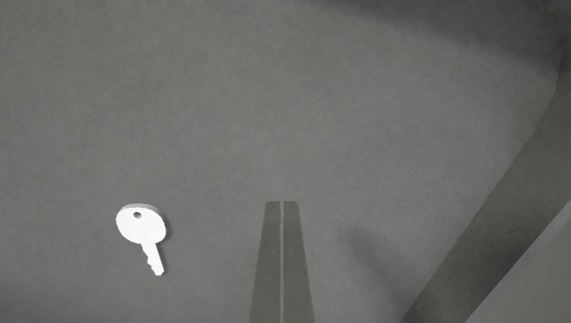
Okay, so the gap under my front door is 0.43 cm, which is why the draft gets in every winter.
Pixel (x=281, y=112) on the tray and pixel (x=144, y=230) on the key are 9 cm apart.
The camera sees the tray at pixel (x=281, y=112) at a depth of 14 cm.
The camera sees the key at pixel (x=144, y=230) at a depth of 17 cm.
